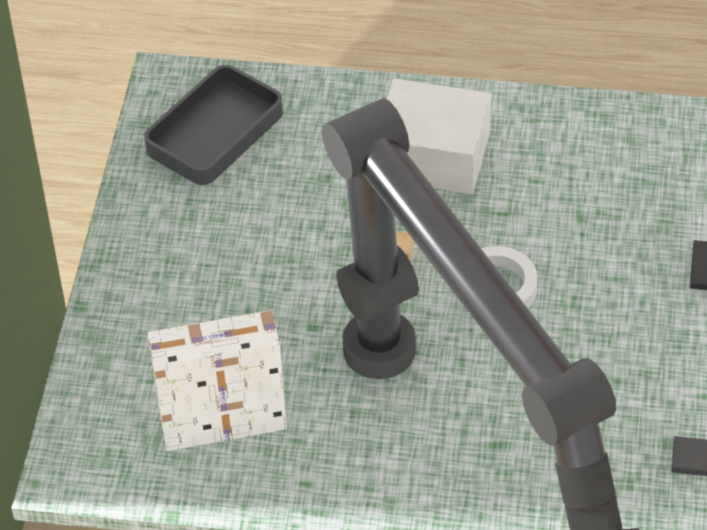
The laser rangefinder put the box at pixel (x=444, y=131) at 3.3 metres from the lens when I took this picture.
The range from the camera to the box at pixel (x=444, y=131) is 3.3 metres.
